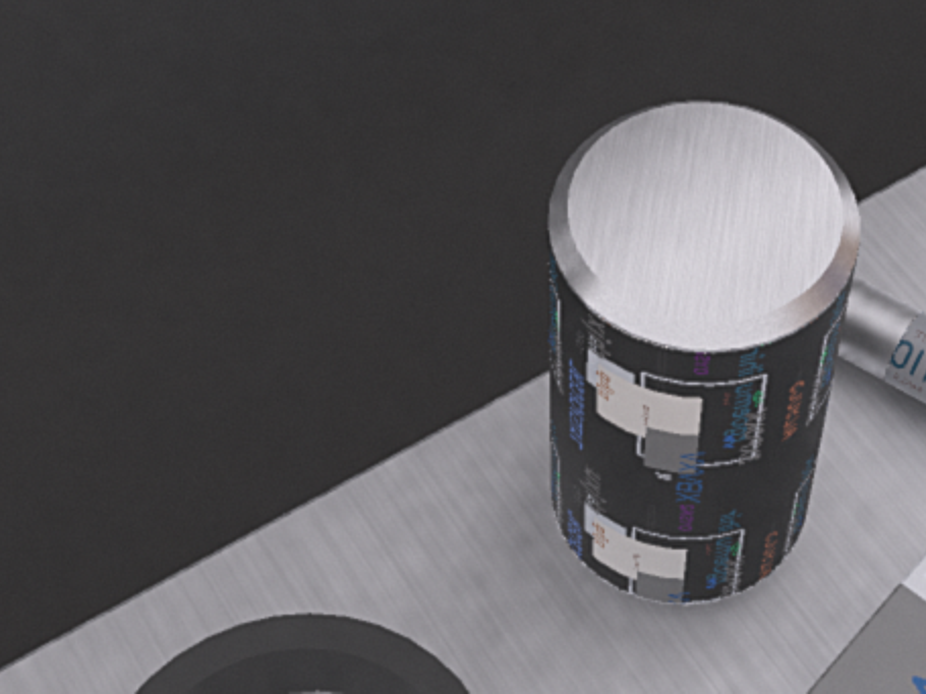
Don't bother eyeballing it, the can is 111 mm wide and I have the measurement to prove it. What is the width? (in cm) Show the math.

True size = 11.1 cm (from the question)
Answer: 11.1 cm
